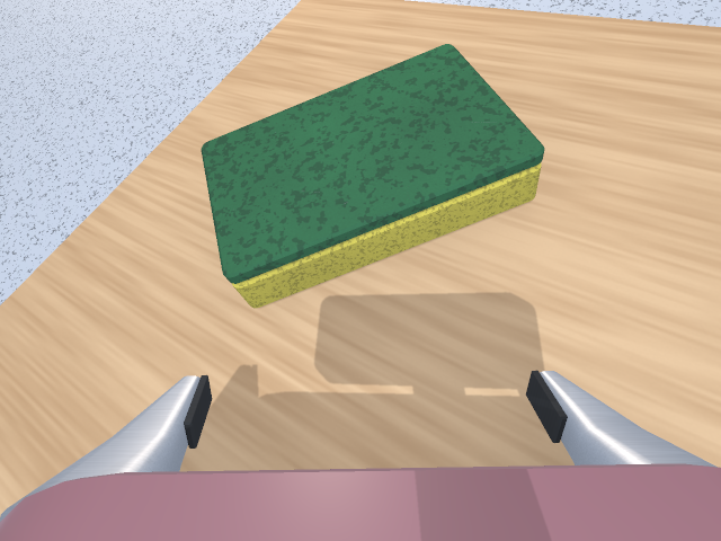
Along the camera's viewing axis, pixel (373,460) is 0.129 m out.
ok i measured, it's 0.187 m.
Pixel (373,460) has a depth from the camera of 0.187 m.
